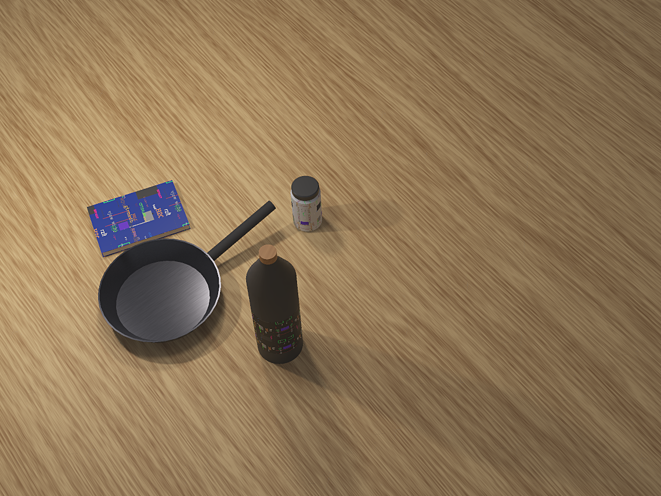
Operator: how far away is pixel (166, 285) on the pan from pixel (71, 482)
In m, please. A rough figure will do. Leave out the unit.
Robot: 0.4
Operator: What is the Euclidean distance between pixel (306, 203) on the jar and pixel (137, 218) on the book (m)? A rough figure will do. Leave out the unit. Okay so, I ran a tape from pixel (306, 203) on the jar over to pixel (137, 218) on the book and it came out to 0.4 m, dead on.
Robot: 0.4
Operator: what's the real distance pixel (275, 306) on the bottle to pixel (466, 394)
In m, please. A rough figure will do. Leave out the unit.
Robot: 0.4
